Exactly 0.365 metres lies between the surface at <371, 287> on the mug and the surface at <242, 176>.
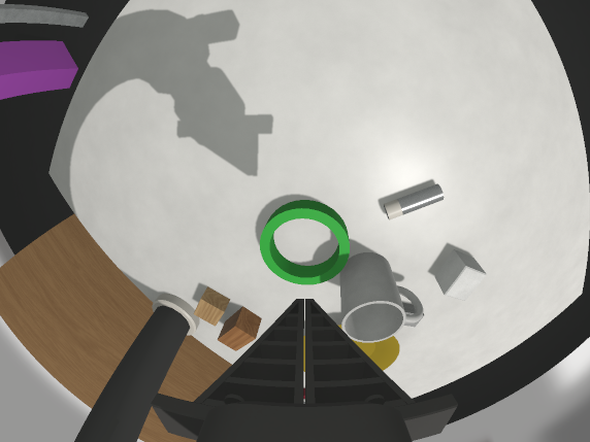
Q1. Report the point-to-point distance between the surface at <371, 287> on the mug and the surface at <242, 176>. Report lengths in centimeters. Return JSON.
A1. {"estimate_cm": 36.5}

